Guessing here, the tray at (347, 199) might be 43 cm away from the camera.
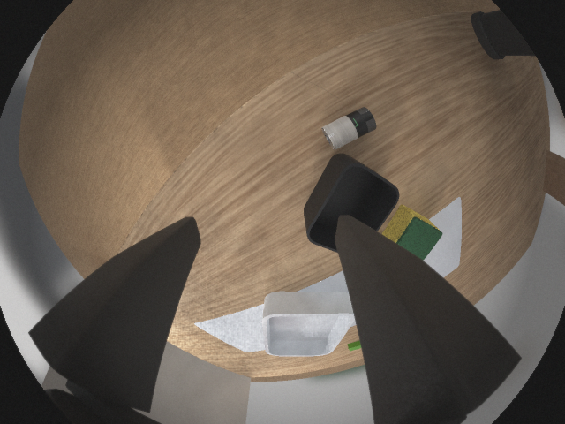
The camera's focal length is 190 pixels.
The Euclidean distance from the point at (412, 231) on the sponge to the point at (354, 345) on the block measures 42.1 cm.
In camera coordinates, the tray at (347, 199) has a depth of 21 cm.
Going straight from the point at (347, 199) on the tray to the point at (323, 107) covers 10.8 cm.
